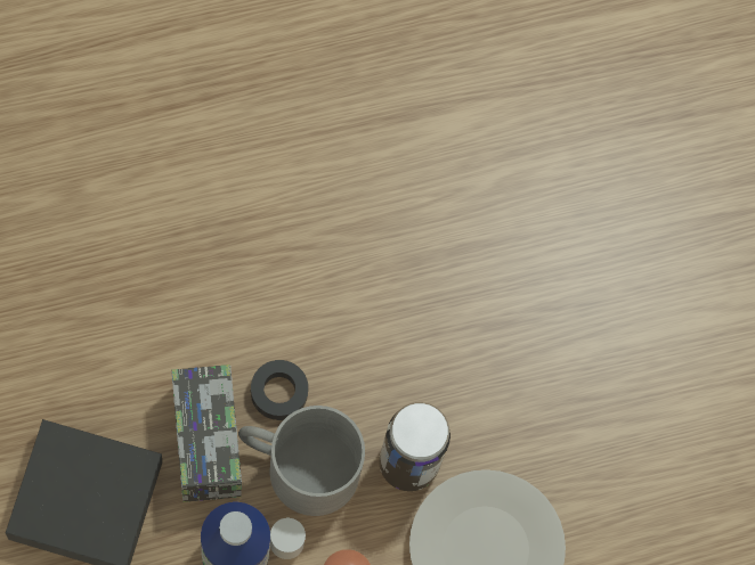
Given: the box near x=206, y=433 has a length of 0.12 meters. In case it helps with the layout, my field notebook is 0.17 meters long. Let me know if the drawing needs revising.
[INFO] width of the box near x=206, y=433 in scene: 0.05 meters
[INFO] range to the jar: 1.98 meters
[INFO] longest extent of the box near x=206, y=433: 0.12 meters
